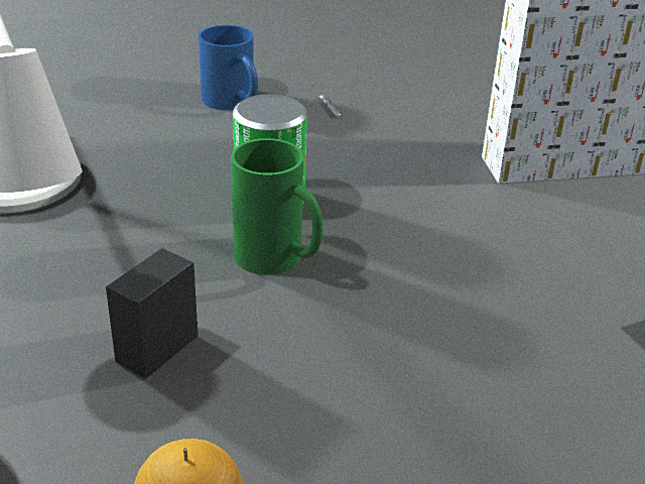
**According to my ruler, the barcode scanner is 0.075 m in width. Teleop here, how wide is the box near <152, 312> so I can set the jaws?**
about 0.074 m

